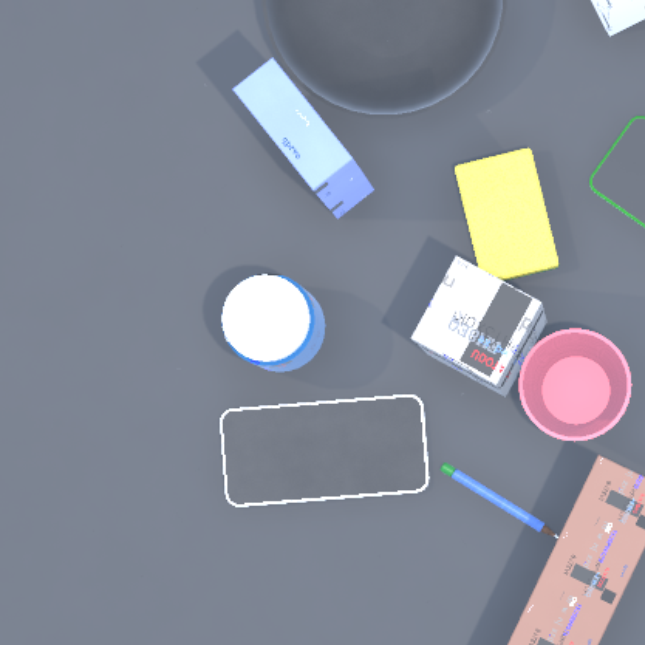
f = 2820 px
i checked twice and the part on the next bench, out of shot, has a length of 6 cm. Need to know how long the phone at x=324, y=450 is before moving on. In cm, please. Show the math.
Depth ≈ 217.5 cm
Edge pixels: (224, 458), (426, 442)
Size in pixels = √((426 - 224)² + (458 - 442)²) = 203 px
Real size = depth × size in pixels / focal length = 217.5 × 203 / 2820 = 15.7 cm
